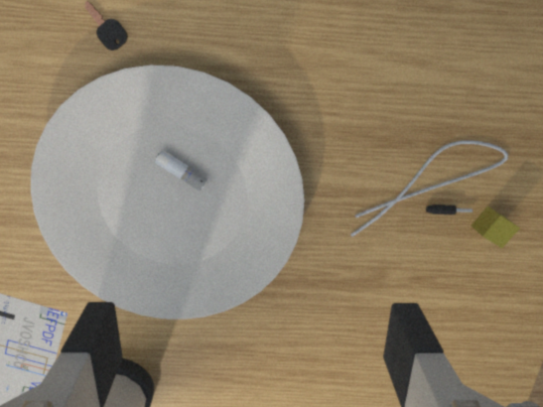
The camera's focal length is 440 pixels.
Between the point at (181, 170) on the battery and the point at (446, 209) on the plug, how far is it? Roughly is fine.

Approx. 26 cm

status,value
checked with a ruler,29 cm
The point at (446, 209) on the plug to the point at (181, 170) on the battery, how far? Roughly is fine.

29 cm

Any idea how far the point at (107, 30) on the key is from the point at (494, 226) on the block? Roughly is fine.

Approx. 44 cm

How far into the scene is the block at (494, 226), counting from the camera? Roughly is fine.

Approx. 48 cm

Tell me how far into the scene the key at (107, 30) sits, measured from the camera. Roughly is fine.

Approx. 42 cm

